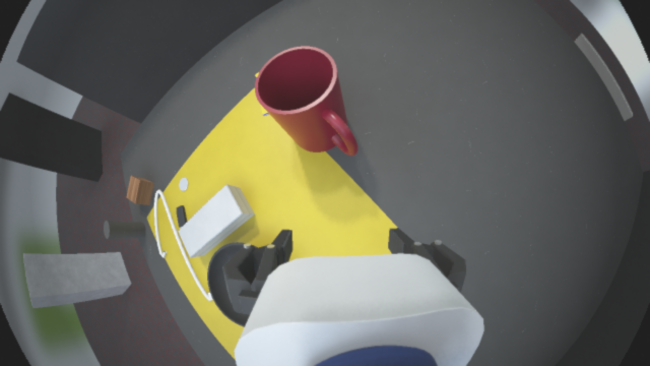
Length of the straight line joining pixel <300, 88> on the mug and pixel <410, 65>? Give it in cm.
roughly 16.5 centimetres
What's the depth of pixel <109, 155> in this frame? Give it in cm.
roughly 129.5 centimetres
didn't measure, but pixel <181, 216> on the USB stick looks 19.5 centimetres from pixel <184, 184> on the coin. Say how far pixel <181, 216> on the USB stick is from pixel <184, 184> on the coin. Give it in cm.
roughly 5.1 centimetres
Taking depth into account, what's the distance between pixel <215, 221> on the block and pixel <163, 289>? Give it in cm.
roughly 21.9 centimetres
